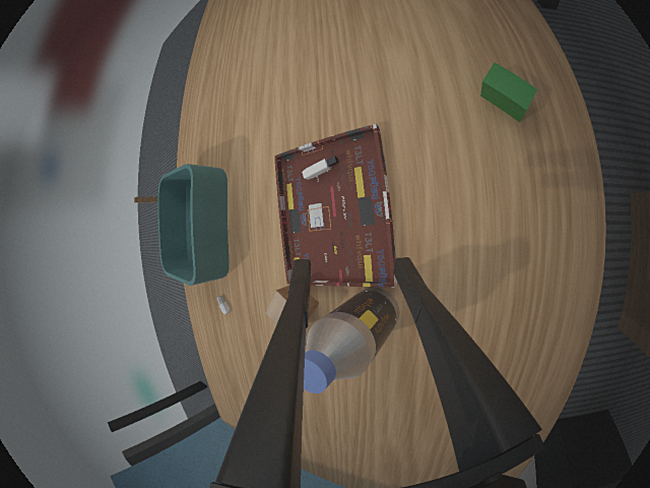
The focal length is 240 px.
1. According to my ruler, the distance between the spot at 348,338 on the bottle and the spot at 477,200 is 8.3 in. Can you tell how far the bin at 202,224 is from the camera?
16.2 in
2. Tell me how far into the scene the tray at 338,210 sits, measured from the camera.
12.8 in
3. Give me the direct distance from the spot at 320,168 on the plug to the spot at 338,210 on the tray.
2.6 in
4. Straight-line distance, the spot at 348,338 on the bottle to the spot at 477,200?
8.3 in
